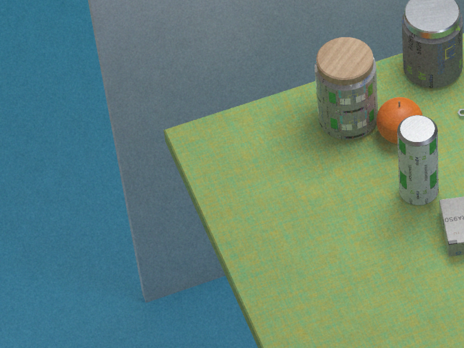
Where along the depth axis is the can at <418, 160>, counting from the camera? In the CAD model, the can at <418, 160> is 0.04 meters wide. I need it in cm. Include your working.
True span ≈ 4.0 cm (as stated)
Endpoints: (397, 160), (437, 159)
Span in pixels = √((437 − 397)² + (160 − 159)²) = 40 px
Focal length ≈ 2280 px
Depth = focal length × true span ÷ span in pixels = 2280 × 4.0 ÷ 40 = 228.0 cm
